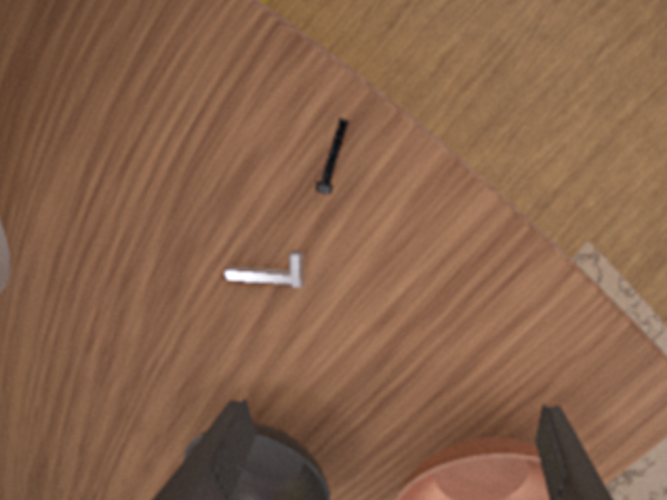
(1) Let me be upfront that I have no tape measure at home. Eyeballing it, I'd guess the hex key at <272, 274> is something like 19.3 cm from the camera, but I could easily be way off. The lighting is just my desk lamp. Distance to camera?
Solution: 25.4 cm
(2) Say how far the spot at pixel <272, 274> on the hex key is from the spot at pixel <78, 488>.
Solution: 36.5 cm
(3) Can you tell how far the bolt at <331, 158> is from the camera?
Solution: 22.6 cm
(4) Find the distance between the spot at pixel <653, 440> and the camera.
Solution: 25.7 cm
